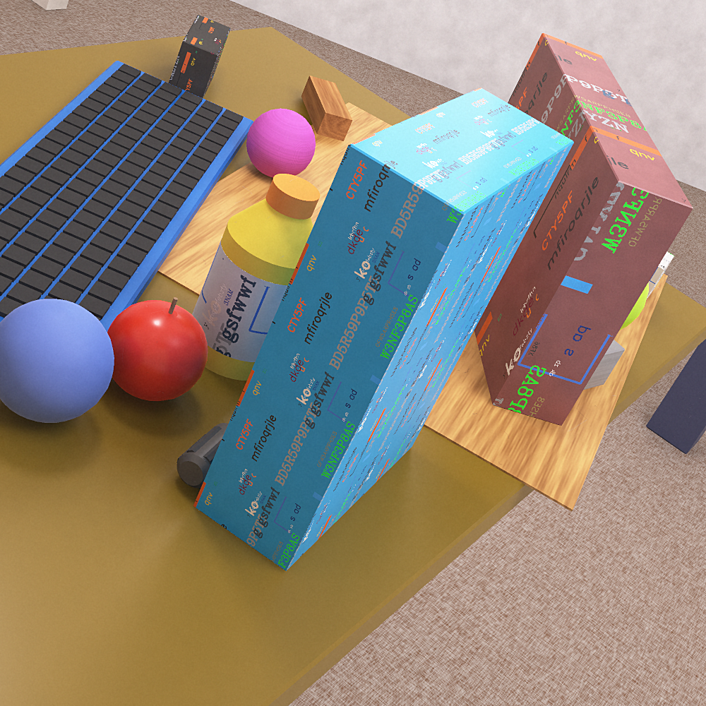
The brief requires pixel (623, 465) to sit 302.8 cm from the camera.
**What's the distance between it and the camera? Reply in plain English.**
The depth of pixel (623, 465) is 235 cm.

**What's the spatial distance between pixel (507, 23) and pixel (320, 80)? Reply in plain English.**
From pixel (507, 23) to pixel (320, 80) it is 255.2 cm.

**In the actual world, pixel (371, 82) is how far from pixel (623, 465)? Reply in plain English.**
A straight line from pixel (371, 82) to pixel (623, 465) would be 157.6 cm long.

